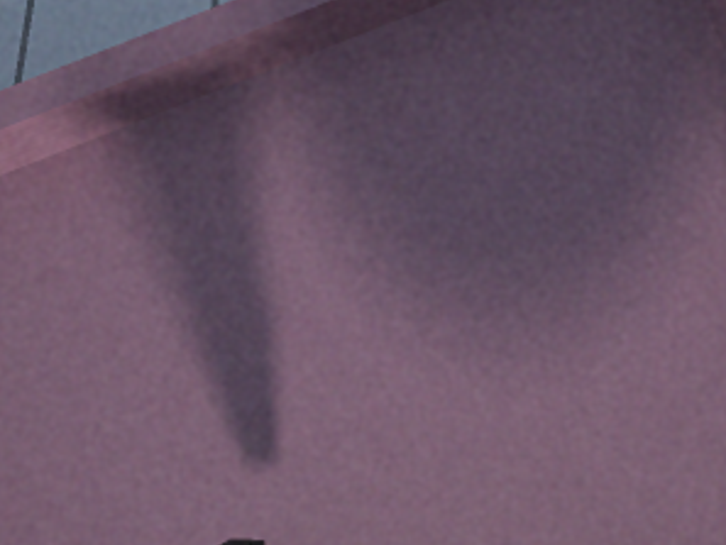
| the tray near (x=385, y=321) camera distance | 11.9 cm |
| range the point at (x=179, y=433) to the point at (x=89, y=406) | 1.8 cm |
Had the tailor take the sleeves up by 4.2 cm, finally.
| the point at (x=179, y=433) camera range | 12.3 cm |
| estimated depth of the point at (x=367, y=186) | 12.3 cm |
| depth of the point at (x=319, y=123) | 12.6 cm |
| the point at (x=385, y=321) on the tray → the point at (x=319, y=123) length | 4.2 cm |
